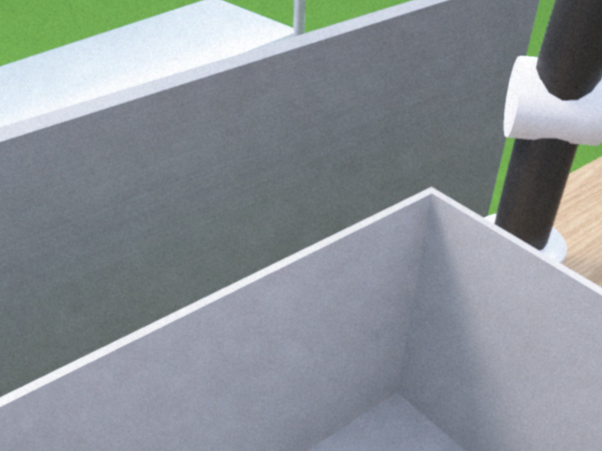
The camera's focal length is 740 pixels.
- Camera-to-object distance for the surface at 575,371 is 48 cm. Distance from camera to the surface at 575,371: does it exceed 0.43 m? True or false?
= true
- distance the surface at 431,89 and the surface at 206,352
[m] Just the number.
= 0.665
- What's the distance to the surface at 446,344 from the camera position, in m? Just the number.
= 0.572
